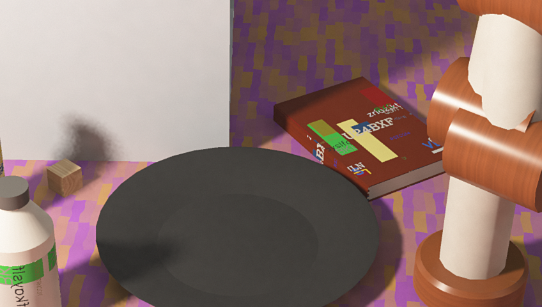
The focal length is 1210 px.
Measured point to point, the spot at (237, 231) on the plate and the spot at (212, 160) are 10 cm apart.
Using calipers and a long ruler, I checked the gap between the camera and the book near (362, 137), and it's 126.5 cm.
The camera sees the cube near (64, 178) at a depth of 118.8 cm.
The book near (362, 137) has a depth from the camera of 126.5 cm.
